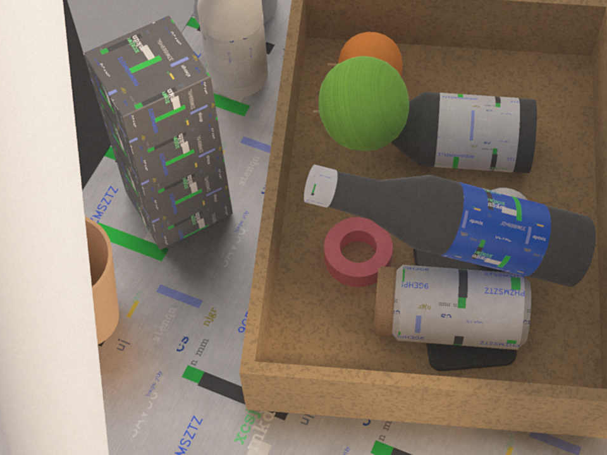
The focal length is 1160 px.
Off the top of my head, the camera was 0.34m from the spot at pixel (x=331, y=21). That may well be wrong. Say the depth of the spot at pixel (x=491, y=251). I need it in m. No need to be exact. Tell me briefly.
Roughly 0.9m from the viewpoint.
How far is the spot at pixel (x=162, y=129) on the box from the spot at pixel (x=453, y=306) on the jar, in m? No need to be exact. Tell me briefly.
It comes to 0.27m.
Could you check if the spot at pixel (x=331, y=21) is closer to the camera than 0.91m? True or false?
False
